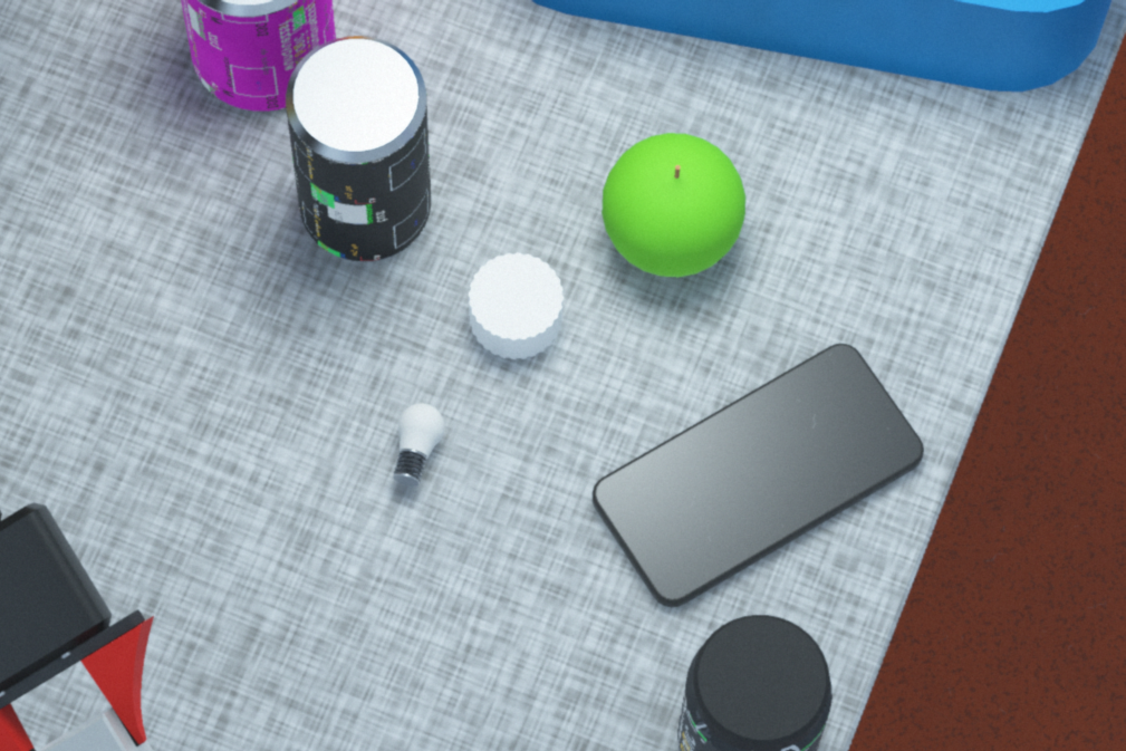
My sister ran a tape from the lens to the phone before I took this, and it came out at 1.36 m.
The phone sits 1.36 m from the camera.
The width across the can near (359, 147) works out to 0.05 m.
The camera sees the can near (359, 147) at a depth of 1.31 m.
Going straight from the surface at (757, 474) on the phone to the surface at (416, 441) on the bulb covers 0.14 m.
